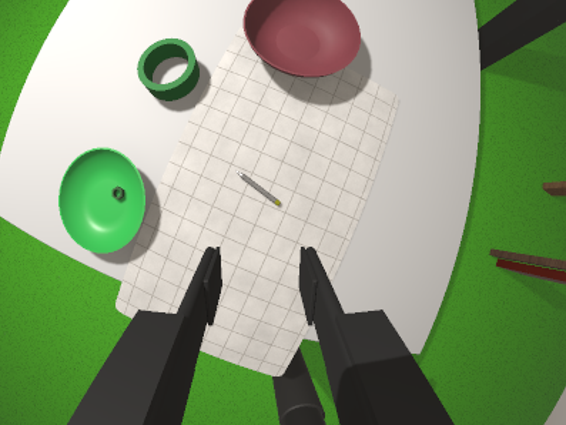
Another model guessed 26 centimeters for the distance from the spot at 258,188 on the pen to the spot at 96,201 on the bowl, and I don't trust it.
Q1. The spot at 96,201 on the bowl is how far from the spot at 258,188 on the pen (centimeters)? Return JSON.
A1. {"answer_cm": 28}

